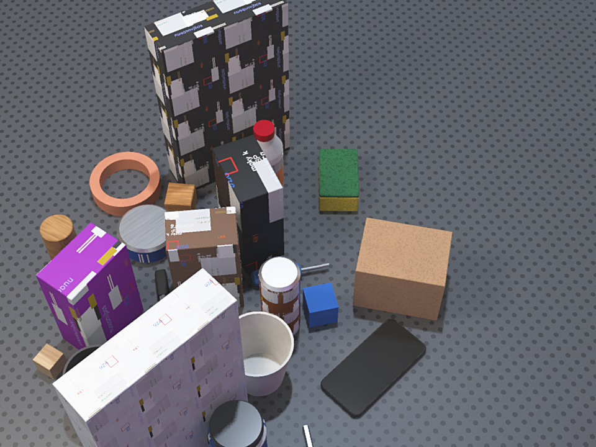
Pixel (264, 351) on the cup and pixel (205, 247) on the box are 0.179 meters apart.
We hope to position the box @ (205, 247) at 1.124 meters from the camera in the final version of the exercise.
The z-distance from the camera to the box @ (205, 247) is 1.179 meters.
